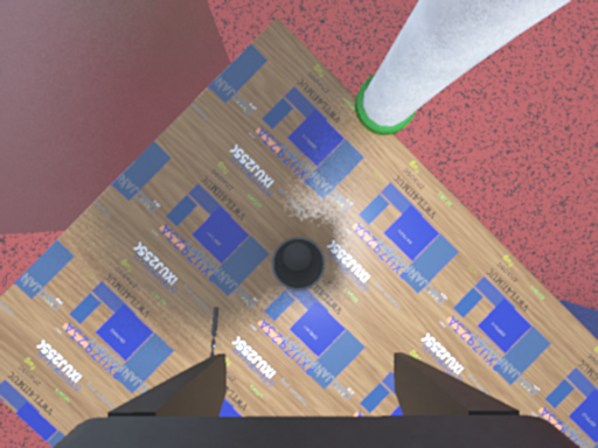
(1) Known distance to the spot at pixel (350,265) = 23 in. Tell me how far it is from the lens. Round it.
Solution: 23 in, going by the figure you gave.
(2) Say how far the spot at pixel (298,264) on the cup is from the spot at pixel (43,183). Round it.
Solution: Straight line: 30 in.
